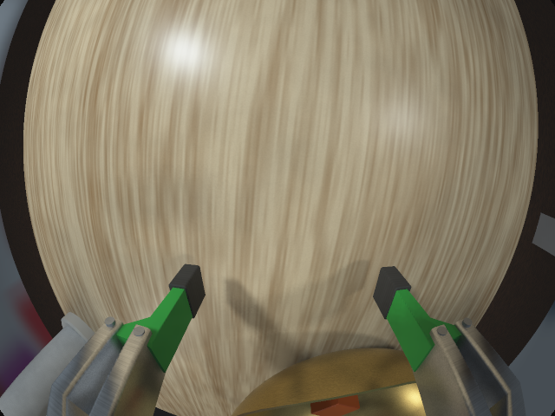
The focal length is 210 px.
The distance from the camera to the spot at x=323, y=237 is 11.7 centimeters.
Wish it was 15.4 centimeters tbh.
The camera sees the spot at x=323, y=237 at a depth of 11.7 centimeters.
